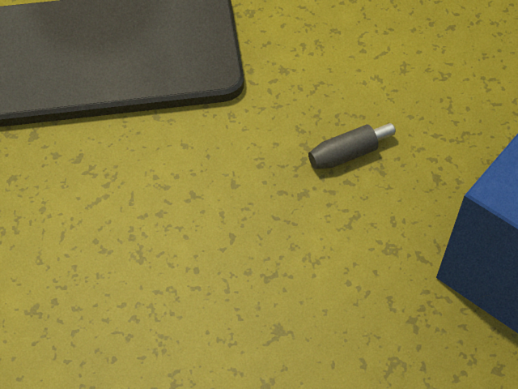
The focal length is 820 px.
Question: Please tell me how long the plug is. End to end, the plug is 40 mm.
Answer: 40 mm.

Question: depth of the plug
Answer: 347 mm.

